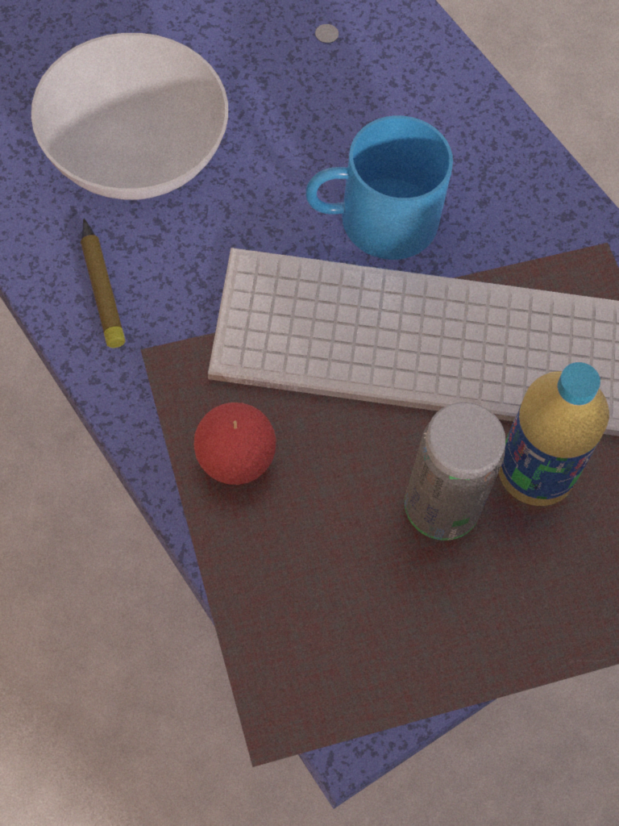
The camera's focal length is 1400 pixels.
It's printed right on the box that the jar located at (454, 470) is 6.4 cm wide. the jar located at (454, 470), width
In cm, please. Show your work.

Actual size ≈ 6.4 cm (as stated)
So the width is 6.4 cm.
